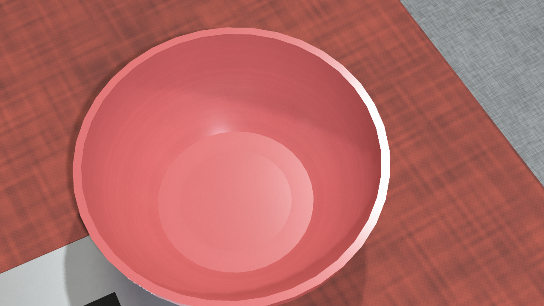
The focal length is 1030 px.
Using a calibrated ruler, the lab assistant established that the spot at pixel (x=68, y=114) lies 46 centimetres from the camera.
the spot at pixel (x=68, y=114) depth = 46 centimetres
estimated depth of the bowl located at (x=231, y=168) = 43.8 centimetres
